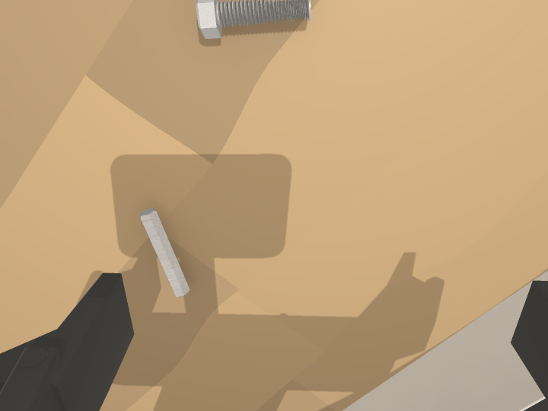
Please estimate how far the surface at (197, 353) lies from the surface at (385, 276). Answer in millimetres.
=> 103 mm
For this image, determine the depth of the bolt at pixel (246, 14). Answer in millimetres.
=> 132 mm
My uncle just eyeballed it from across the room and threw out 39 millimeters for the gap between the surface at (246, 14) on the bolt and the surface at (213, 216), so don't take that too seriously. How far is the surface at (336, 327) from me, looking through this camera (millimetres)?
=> 201 mm
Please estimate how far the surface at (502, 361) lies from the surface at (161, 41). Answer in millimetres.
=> 214 mm
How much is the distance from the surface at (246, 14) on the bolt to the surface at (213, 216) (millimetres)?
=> 81 mm
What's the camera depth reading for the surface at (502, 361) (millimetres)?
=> 207 mm
